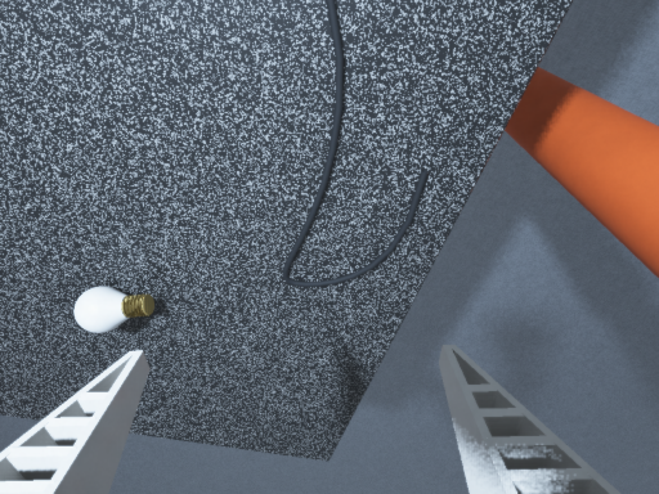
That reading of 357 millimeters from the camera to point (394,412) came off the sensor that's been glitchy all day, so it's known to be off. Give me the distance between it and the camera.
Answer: About 1968 millimeters.
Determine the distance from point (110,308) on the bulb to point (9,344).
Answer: About 144 millimeters.
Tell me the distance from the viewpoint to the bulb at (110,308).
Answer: About 292 millimeters.
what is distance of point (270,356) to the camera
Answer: About 362 millimeters.
